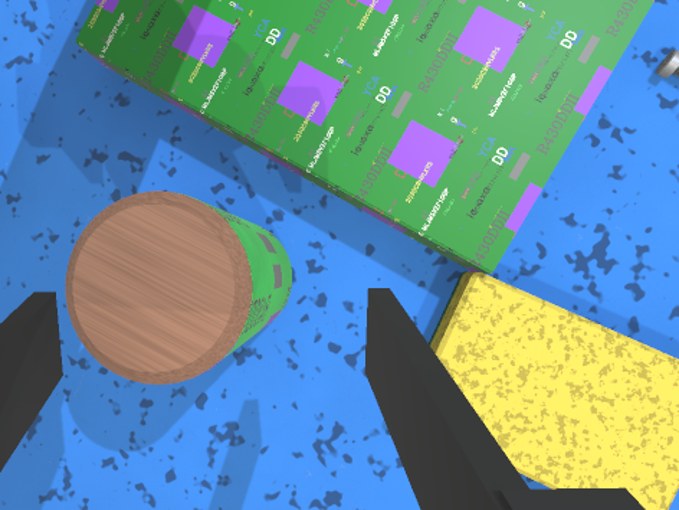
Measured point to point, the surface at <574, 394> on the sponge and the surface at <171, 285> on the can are 178 mm apart.
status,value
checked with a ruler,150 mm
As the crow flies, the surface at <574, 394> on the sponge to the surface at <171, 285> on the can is 150 mm.
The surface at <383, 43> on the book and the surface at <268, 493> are 176 mm apart.
